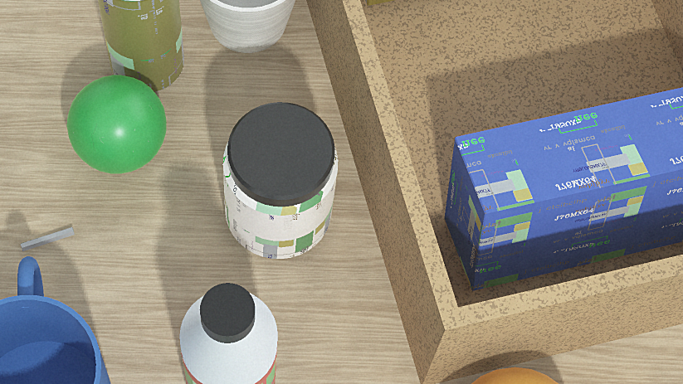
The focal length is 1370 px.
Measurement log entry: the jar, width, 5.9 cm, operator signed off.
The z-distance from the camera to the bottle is 62.6 cm.
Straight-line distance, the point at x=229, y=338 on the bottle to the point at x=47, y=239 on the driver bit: 18.9 cm.
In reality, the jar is 5.9 cm wide.
